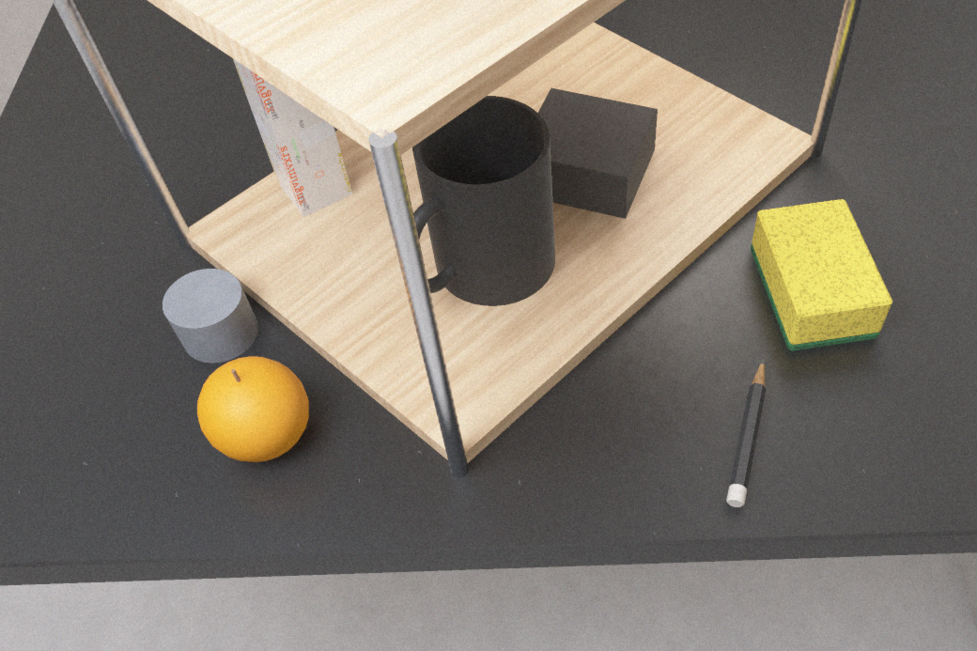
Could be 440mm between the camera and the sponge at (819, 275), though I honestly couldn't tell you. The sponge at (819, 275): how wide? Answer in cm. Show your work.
Distance ≈ 64.0 cm
Endpoints: (767, 293), (869, 255)
Size in the image = √((869 - 767)² + (293 - 255)²) = 109 px
Focal length ≈ 930 px
Actual size = distance × size in the image / focal length = 64.0 × 109 / 930 = 7.5 cm
